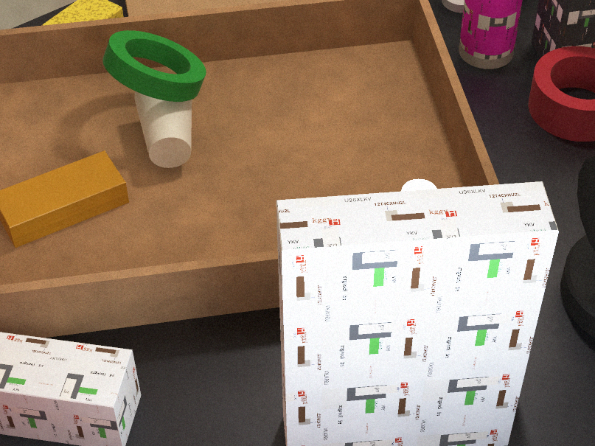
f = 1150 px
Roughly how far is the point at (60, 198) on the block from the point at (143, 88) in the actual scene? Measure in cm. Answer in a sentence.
The distance is about 14.7 centimetres.
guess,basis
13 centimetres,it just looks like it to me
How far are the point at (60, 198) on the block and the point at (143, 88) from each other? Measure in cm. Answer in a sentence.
My estimate is 14.7 centimetres.
